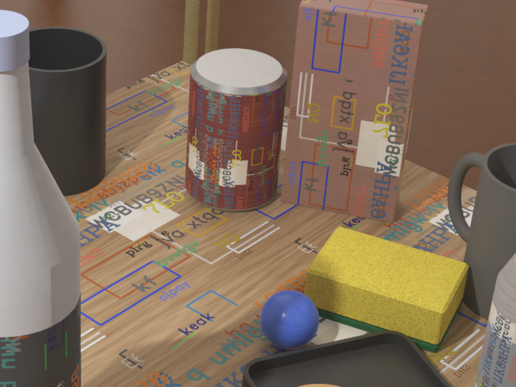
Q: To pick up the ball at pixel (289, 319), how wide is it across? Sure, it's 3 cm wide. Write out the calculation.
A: Physical span ≈ 3.0 cm, as given
So the width is 3.0 cm.
